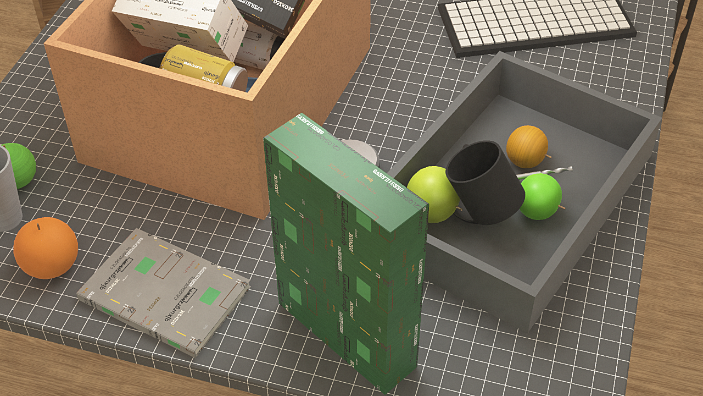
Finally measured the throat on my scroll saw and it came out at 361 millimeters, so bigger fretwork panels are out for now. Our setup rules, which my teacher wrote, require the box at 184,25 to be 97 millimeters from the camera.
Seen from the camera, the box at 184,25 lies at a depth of 1402 millimeters.
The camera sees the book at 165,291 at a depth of 1326 millimeters.
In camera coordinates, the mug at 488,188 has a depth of 1305 millimeters.
